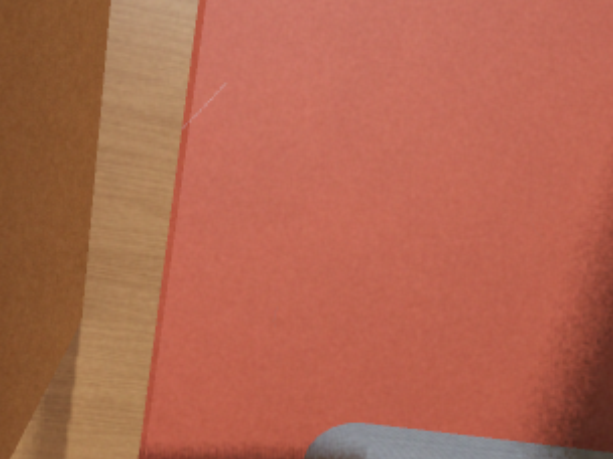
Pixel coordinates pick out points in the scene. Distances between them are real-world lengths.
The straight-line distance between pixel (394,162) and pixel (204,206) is 5.3 cm.
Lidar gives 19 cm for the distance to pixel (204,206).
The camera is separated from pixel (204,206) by 19 cm.
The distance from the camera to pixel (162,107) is 107 cm.
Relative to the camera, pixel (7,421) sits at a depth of 73 cm.
